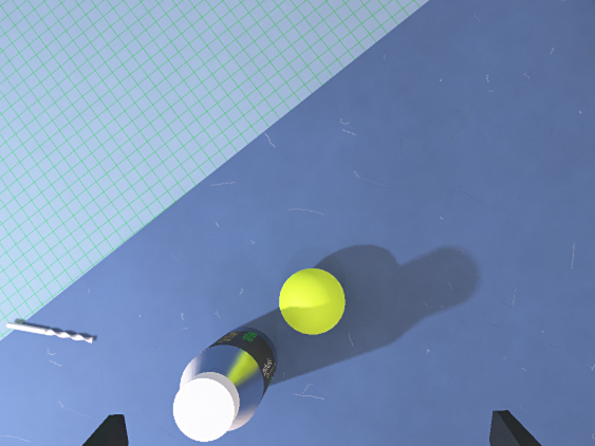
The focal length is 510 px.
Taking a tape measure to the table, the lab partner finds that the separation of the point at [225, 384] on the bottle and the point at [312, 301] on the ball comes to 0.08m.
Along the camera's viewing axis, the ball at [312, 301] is 0.3m out.
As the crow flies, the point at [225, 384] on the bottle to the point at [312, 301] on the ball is 0.08m.
